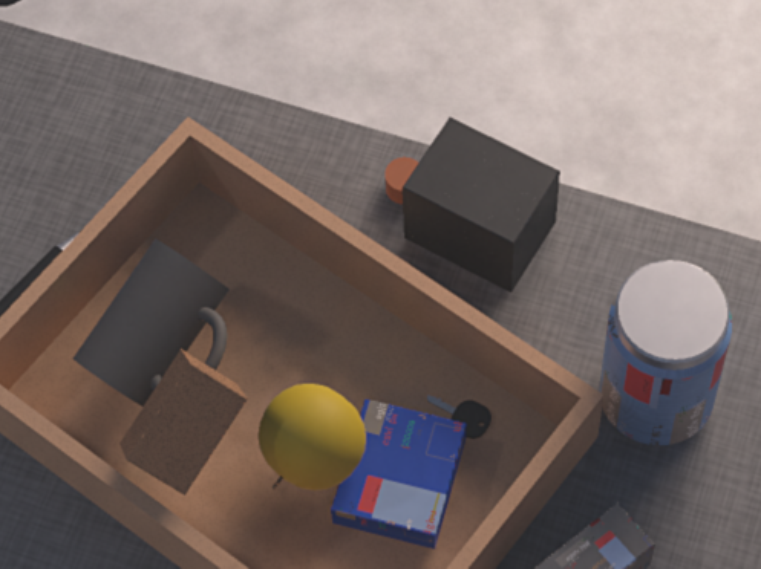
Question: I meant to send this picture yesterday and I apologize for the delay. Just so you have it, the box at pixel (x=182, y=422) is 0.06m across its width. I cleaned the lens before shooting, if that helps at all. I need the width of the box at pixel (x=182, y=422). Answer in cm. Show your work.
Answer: Real size = 6.0 cm, as given
There's nothing to calculate: the width is 6.0 cm.
